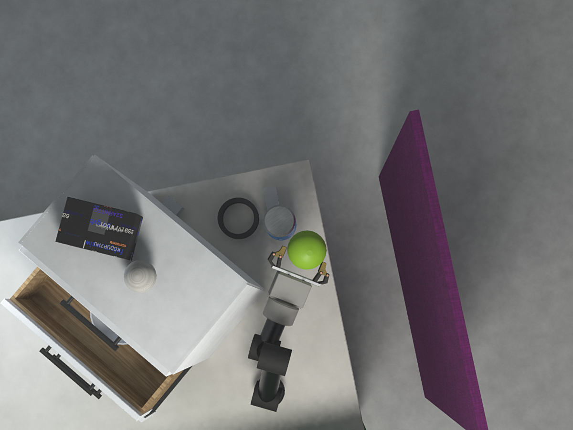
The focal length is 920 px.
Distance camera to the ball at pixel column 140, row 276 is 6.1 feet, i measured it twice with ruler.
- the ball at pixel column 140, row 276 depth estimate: 6.1 feet.
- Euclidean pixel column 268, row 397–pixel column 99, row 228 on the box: 2.3 feet.
